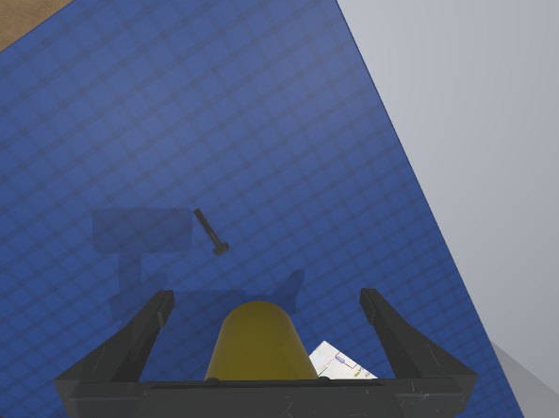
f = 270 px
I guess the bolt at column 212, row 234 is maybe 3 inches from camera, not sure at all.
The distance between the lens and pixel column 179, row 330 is 8 inches.
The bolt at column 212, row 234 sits 7 inches from the camera.
